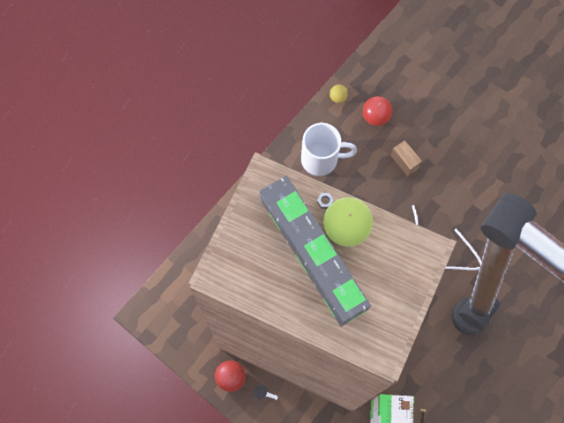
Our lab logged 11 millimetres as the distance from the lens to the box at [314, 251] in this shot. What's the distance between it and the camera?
I think there's been a mix-up: it looks like 1087 millimetres, not 11 millimetres.
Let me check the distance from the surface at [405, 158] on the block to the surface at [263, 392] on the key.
around 568 millimetres
